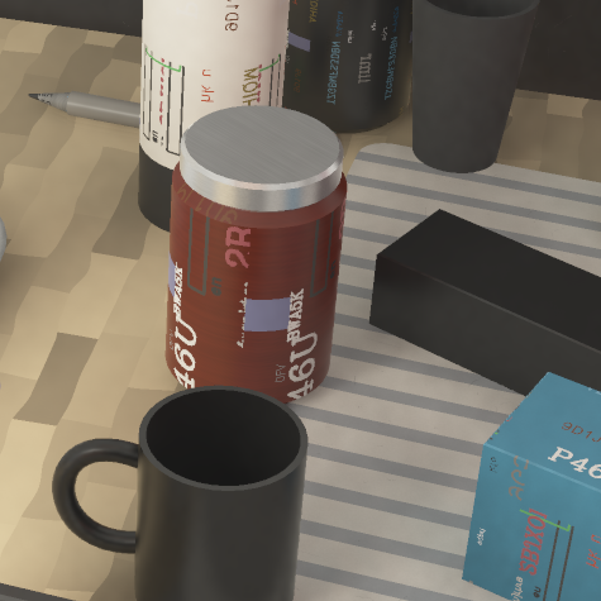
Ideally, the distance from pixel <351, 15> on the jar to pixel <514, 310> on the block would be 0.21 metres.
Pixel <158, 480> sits 0.82 metres from the camera.
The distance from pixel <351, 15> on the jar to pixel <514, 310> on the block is 0.25 metres.
